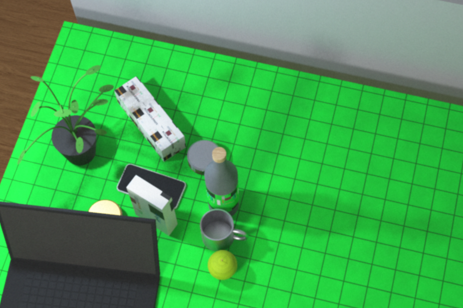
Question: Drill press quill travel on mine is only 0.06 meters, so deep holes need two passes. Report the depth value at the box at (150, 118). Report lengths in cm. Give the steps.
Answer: True size ~ 22.1 cm
Edge pixels: (123, 84), (177, 152)
Size in pixels = sqrt((177 - 123)**2 + (152 - 84)**2) = 87 px
Focal length ~ 940 px
Depth = focal length * true size / size in pixels = 940 * 22.1 / 87 = 238.8 cm
